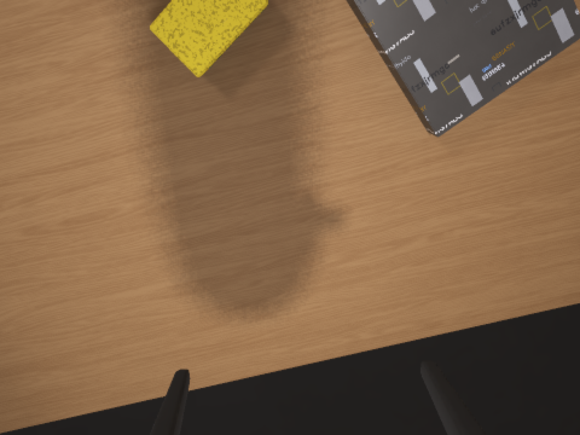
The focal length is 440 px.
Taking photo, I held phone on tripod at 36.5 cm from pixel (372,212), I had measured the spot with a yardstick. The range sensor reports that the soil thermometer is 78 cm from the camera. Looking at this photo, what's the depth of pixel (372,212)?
36.5 cm
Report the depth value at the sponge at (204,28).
roughly 28.2 cm
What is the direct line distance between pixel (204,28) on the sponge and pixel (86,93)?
roughly 10.3 cm
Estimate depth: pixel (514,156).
roughly 35.5 cm
